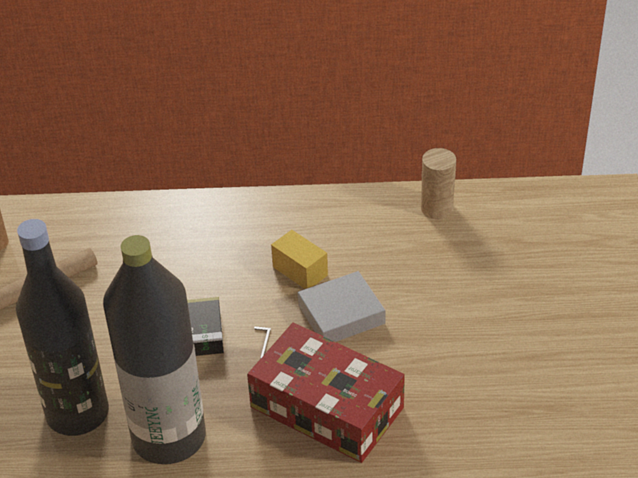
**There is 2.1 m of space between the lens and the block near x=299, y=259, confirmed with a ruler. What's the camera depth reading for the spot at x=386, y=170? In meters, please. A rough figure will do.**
2.8 m.

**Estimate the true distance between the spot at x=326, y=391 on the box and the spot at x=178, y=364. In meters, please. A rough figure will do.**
0.2 m.

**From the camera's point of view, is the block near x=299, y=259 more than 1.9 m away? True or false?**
True.

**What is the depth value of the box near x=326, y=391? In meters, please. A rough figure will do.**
1.9 m.

